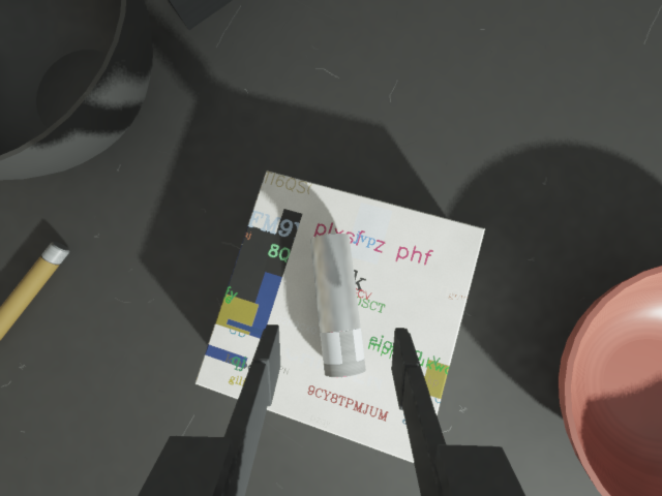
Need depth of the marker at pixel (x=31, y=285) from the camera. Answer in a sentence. The distance from the camera to the marker at pixel (x=31, y=285) is 25.1 centimeters.
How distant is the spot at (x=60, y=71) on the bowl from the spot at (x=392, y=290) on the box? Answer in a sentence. Taking depth into account, the spot at (x=392, y=290) on the box and the spot at (x=60, y=71) on the bowl are 30.9 centimeters apart.
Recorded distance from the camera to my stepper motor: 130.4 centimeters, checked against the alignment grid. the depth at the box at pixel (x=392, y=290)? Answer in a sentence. The distance between the lens and the box at pixel (x=392, y=290) is 19.3 centimeters.
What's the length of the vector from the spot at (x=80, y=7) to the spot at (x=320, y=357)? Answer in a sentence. Measured in 3D, the distance from the spot at (x=80, y=7) to the spot at (x=320, y=357) is 31.6 centimeters.
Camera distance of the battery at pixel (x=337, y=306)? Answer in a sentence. The distance between the lens and the battery at pixel (x=337, y=306) is 17.4 centimeters.
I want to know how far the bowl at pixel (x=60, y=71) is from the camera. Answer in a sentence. The depth of the bowl at pixel (x=60, y=71) is 28.2 centimeters.
